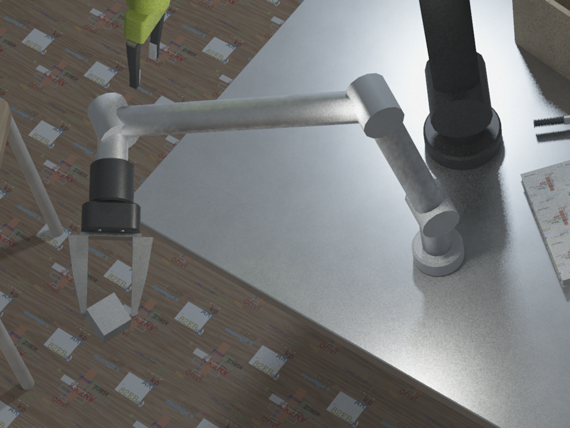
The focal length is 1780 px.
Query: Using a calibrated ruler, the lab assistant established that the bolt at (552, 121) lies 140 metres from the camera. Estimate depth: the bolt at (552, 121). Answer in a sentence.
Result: 140 metres can't be right. It looks like about 2.94 metres.
